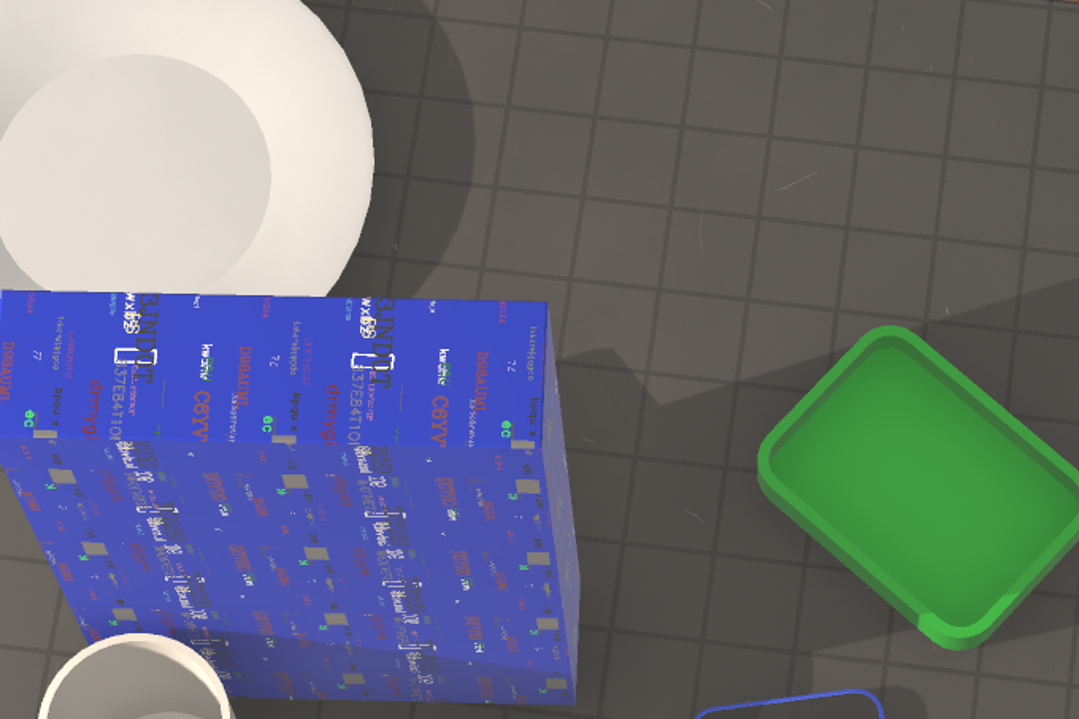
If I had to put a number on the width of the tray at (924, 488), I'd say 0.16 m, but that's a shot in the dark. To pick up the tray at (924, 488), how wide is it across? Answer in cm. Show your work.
Distance from the camera ≈ 167.9 cm
Edges: (812, 389), (1037, 583)
Span in the image = √((1037 - 812)² + (583 - 389)²) = 297 px
Focal length ≈ 4330 px
Physical span = distance from the camera · span in the image / focal length = 167.9 · 297 / 4330 = 11.5 cm
